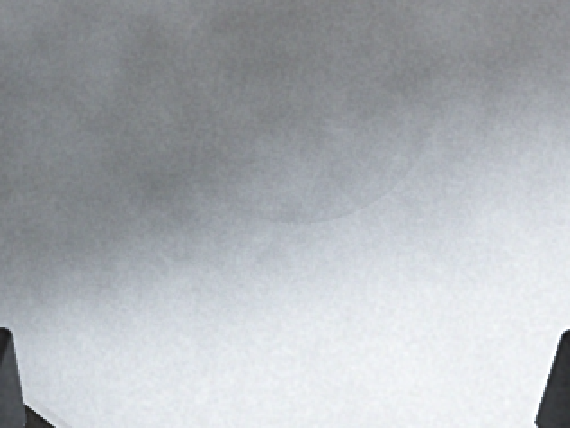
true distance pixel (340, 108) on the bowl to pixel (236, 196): 36 mm
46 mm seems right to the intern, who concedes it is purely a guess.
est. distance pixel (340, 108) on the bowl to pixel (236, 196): 36 mm
